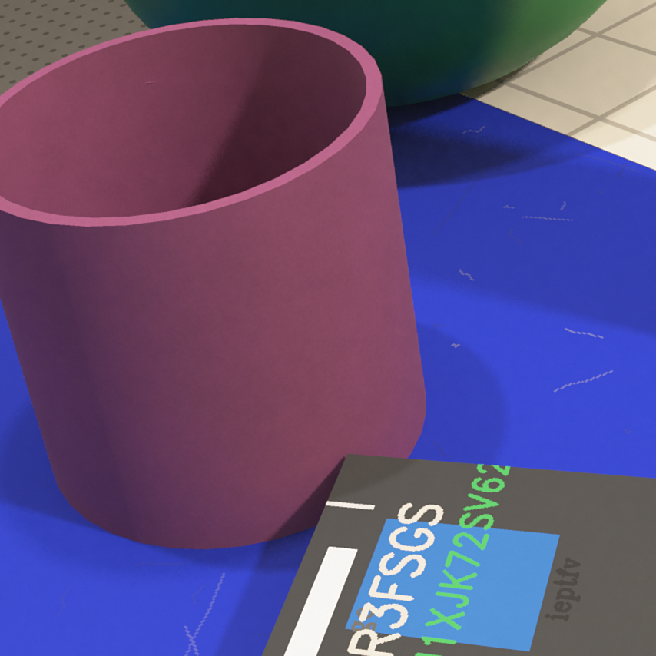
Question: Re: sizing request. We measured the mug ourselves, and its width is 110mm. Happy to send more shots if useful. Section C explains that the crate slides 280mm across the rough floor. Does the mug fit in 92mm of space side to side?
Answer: no

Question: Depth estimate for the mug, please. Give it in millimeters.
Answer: ~412mm

